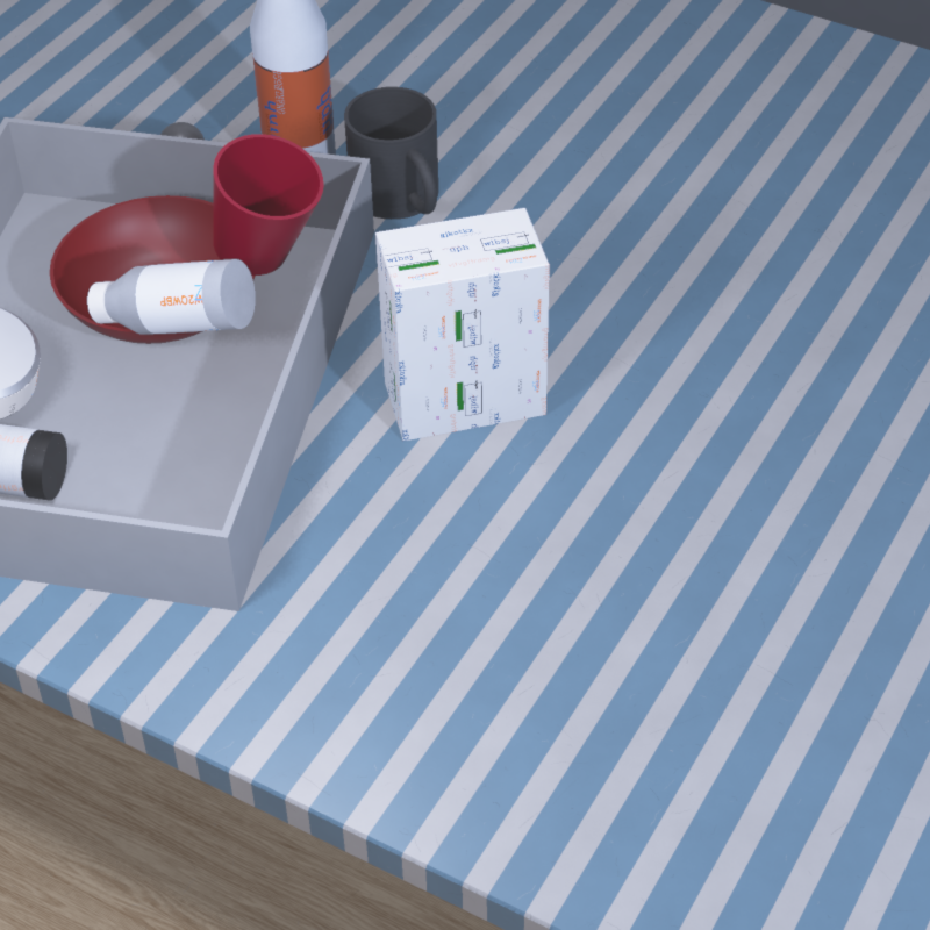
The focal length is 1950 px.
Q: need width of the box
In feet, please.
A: 0.4
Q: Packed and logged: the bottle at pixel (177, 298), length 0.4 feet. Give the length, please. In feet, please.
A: 0.4
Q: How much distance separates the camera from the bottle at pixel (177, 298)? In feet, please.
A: 4.4
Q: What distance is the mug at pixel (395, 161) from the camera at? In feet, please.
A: 5
